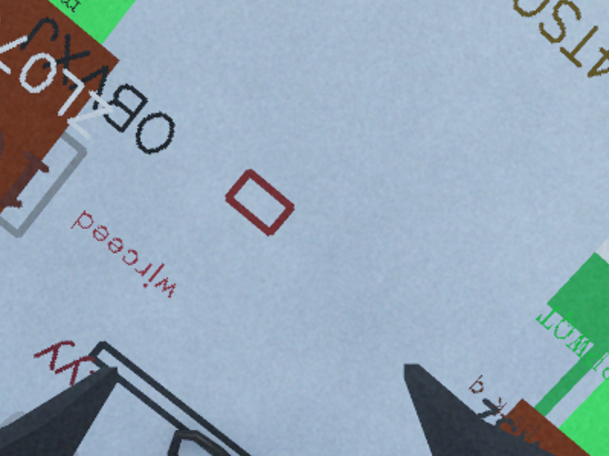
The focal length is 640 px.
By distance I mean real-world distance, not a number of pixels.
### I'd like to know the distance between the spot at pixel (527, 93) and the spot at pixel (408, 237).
Roughly 2.1in.

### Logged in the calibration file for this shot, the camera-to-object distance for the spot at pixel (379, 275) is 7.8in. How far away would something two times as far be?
Going by the figure you gave, it's 15.6in.

